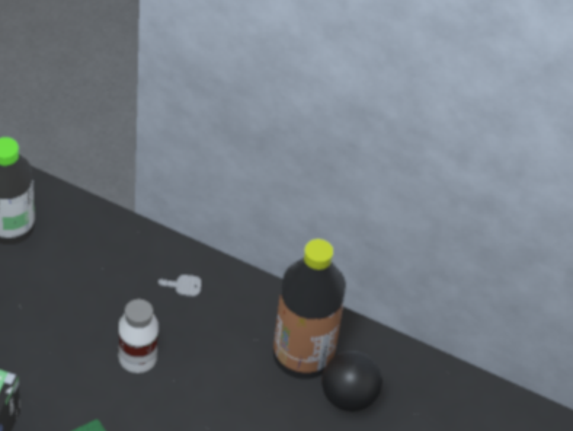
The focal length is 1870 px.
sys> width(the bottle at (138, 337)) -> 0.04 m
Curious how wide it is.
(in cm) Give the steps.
Actual size ~ 4.0 cm (from the question)
No estimate is needed, so the answer is 4.0 cm.
